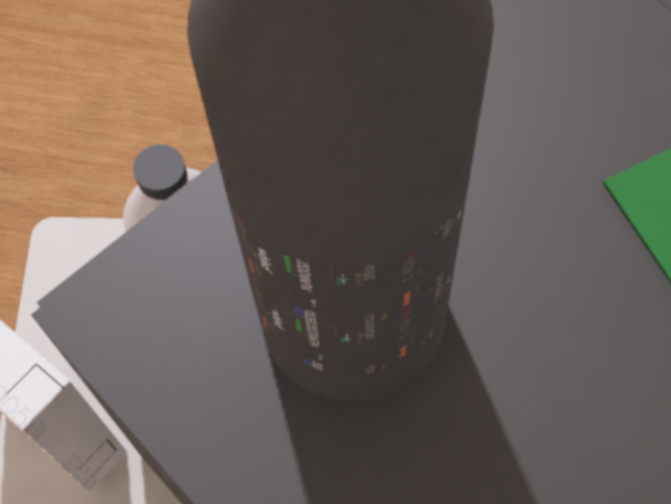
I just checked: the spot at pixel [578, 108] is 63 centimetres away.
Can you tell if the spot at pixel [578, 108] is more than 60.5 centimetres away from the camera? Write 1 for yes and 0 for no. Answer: 1
